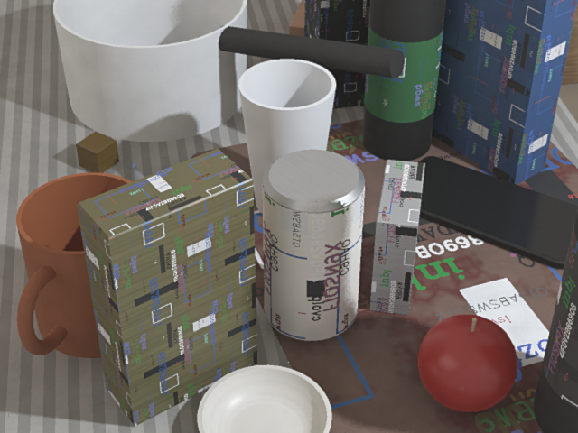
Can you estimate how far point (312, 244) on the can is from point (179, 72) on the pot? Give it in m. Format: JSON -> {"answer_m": 0.274}
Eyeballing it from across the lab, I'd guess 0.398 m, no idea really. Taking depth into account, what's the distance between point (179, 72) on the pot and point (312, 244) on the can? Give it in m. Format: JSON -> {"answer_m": 0.274}
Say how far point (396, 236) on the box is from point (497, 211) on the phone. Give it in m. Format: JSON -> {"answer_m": 0.155}
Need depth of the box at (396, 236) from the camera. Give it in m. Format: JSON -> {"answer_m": 0.69}
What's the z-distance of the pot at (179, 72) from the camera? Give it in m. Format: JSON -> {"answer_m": 0.863}
